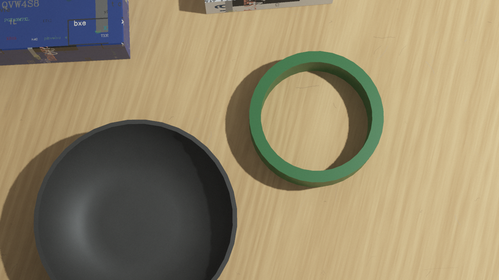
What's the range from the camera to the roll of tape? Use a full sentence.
The distance between the lens and the roll of tape is 66 cm.

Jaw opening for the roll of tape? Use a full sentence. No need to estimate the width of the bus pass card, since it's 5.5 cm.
The span of the roll of tape from edge to edge is 9.1 cm.

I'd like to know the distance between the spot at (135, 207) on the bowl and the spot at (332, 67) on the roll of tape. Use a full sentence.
Measured point to point, the spot at (135, 207) on the bowl and the spot at (332, 67) on the roll of tape are 16.7 cm apart.

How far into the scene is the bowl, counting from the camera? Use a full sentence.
The range from the camera to the bowl is 65.4 cm.

